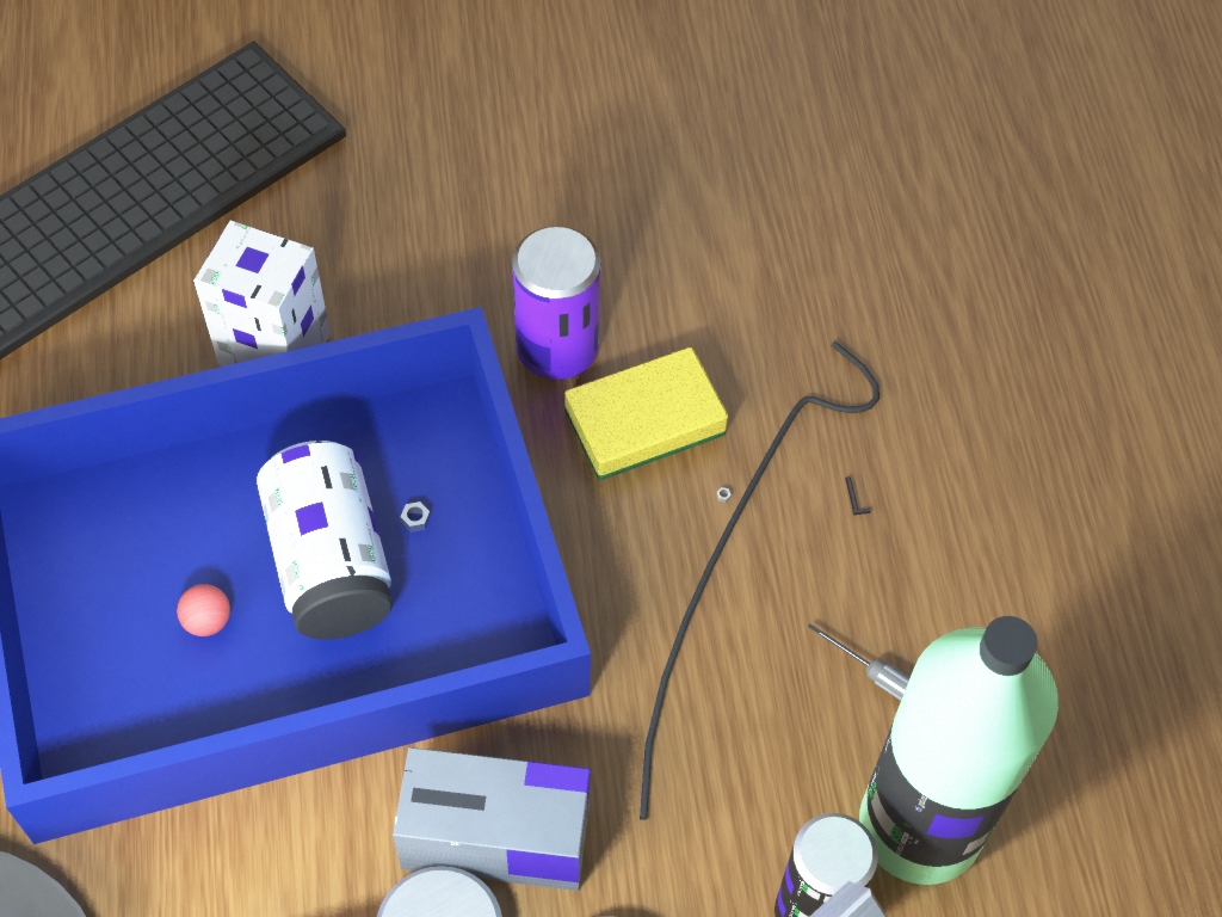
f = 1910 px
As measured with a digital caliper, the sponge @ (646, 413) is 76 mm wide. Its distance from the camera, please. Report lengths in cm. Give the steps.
Real span ≈ 7.6 cm (given)
Edge pixels: (630, 368), (663, 458)
Span in the image = √((663 − 630)² + (458 − 368)²) = 96 px
Distance from the camera = focal length × real span / span in the image = 1910 × 7.6 / 96 = 151.2 cm
